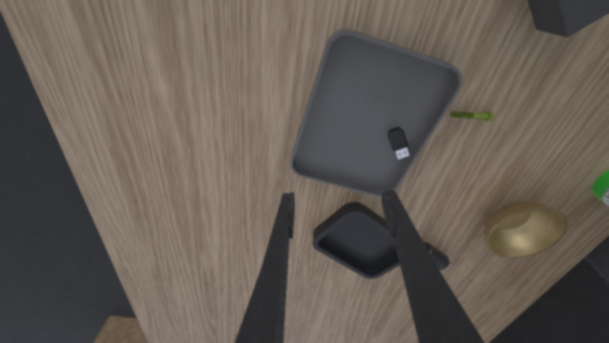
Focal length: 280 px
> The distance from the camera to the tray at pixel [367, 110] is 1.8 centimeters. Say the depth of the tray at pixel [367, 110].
That 1.8 centimeters doesn't fit this picture. I'd estimate 27.2 centimeters.
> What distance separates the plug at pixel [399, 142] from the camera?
28.2 centimeters
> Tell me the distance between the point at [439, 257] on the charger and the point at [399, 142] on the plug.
18.7 centimeters
